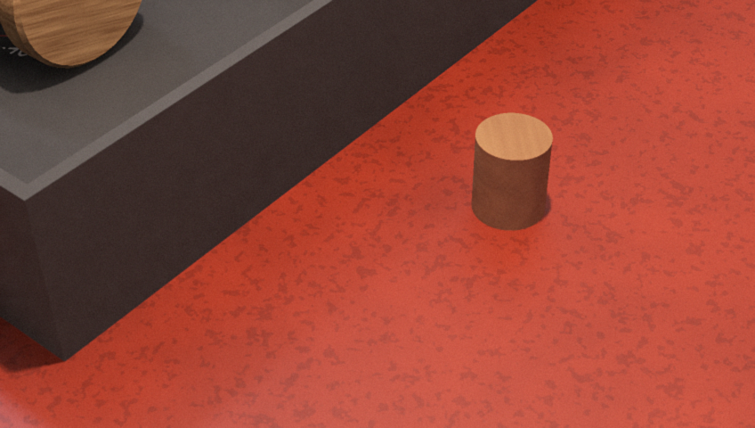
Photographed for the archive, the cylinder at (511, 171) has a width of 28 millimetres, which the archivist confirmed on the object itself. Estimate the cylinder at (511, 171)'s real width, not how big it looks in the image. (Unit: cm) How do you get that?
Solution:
Actual size = 2.8 cm (given)
No estimate is needed, so the answer is 2.8 cm.
